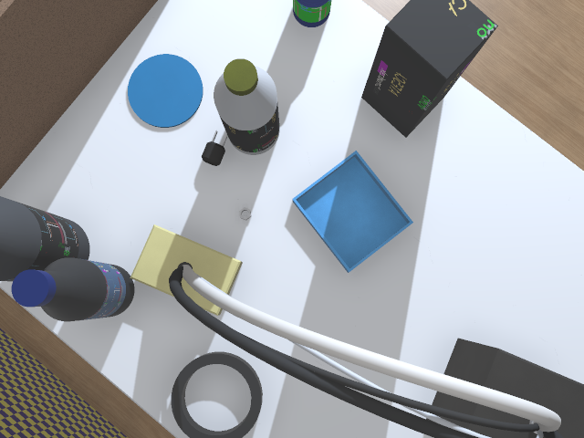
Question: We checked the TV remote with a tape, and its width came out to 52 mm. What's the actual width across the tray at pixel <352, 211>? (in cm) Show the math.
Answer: Depth ≈ 77.5 cm
Edge pixels: (320, 236), (384, 186)
Size in pixels = √((384 − 320)² + (236 − 186)²) = 81 px
Focal length ≈ 680 px
Real size = depth × size in pixels / focal length = 77.5 × 81 / 680 = 9.2 cm
